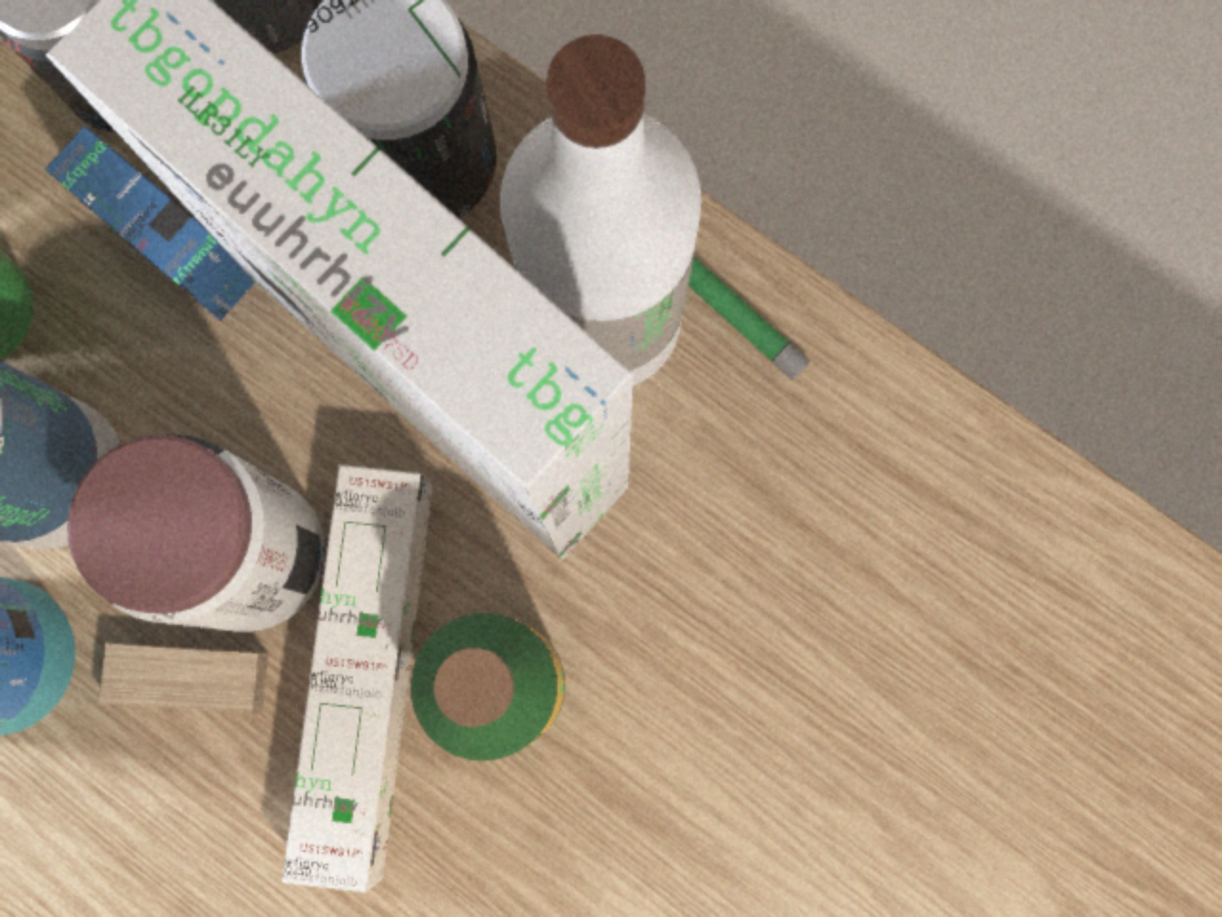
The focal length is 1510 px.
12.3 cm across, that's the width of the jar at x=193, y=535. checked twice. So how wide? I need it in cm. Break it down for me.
Actual size ≈ 12.3 cm (from the question)
No estimate is needed, so the answer is 12.3 cm.
